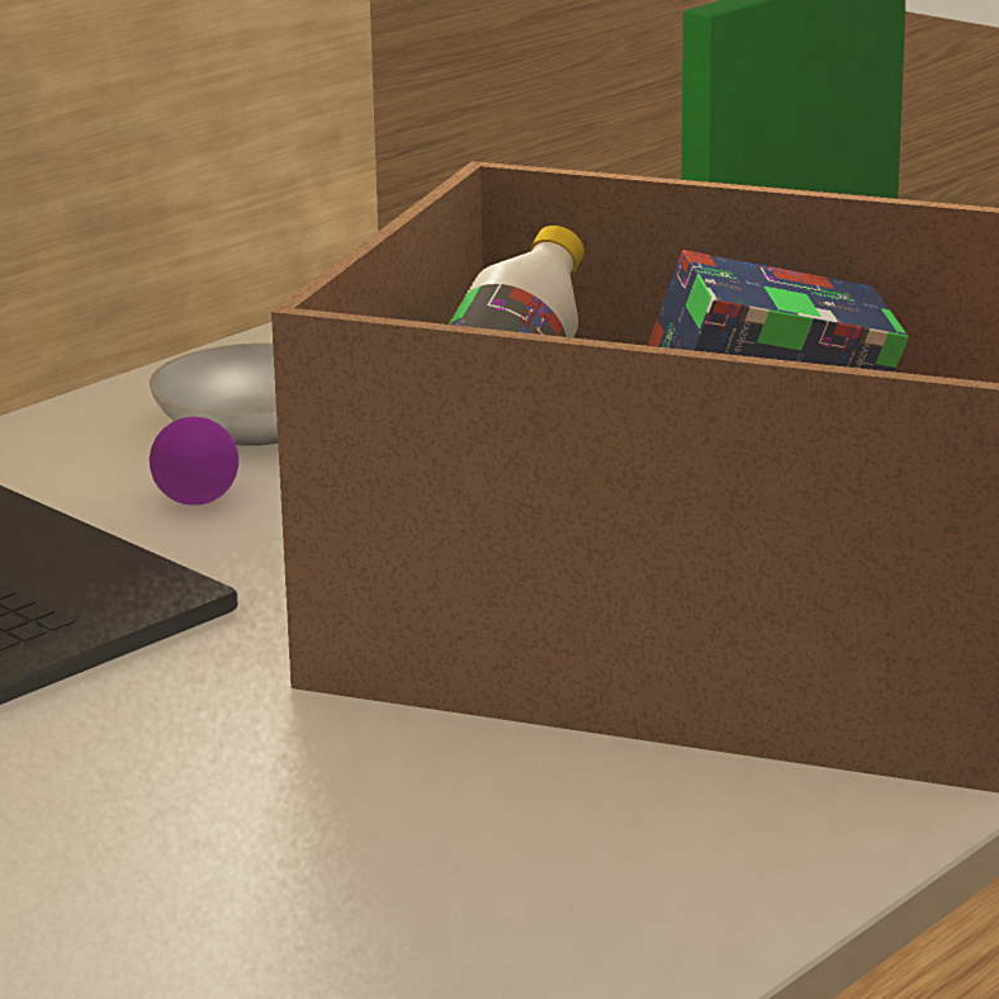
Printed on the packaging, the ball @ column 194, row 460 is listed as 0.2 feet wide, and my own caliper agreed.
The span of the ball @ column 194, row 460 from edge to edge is 0.2 feet.
